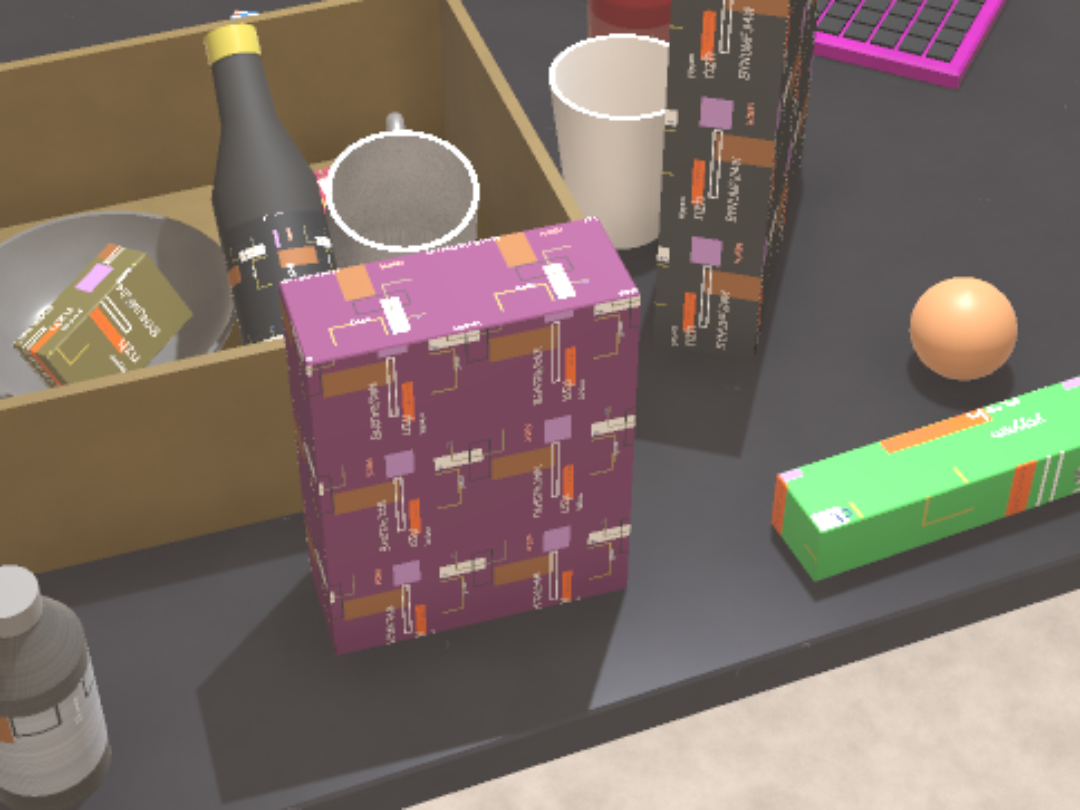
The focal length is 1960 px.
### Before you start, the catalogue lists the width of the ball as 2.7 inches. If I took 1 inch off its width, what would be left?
1.7 inches

